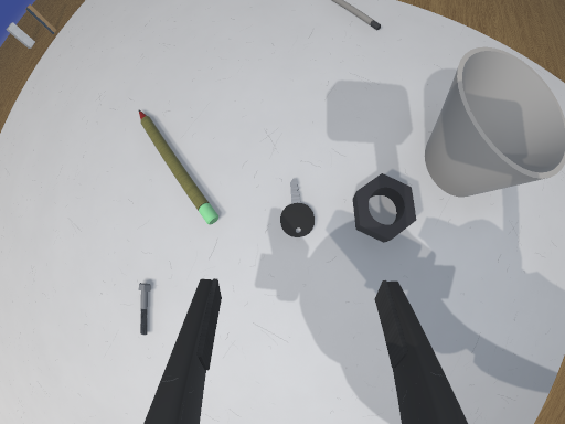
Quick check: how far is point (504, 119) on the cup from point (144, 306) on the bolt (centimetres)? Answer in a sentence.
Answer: Between point (504, 119) on the cup and point (144, 306) on the bolt, the distance is 30.6 cm.
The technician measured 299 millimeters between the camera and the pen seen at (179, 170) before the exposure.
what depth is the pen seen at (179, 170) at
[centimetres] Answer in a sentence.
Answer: Relative to the camera, the pen seen at (179, 170) sits at a depth of 29.9 cm.
